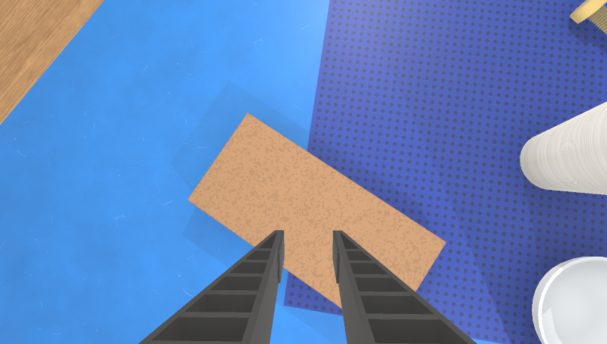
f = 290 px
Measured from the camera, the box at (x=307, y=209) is 28.4 cm away.
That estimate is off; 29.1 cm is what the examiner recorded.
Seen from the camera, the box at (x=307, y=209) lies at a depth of 29.1 cm.
